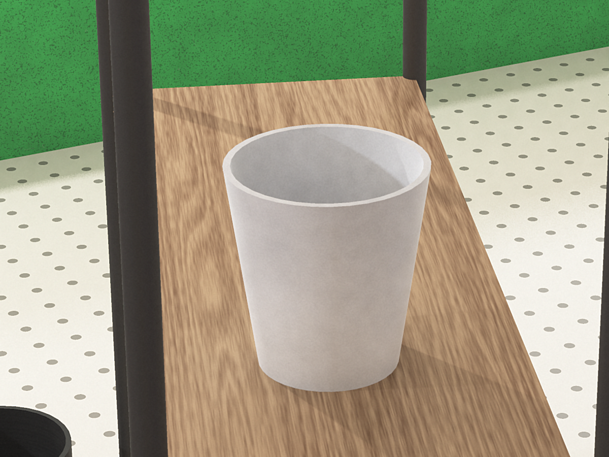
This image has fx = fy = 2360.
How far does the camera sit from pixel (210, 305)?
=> It's about 1013 millimeters away.
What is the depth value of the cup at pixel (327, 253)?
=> Roughly 906 millimeters.
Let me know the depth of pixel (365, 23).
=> Its depth is about 1977 millimeters.
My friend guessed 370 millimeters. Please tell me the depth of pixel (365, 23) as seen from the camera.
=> 1977 millimeters, roughly.
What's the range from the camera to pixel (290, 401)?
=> Pixel (290, 401) sits about 936 millimeters away.
